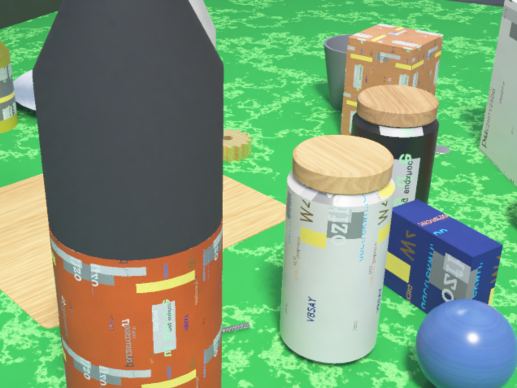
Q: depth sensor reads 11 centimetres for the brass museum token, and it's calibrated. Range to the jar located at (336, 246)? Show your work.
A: True size ≈ 15.2 cm
Edges: (331, 364), (343, 135)
Apparent size = √((343 − 331)² + (364 − 135)²) = 229 px
Focal length ≈ 770 px
Depth = focal length × true size / apparent size = 770 × 15.2 / 229 = 51.1 cm
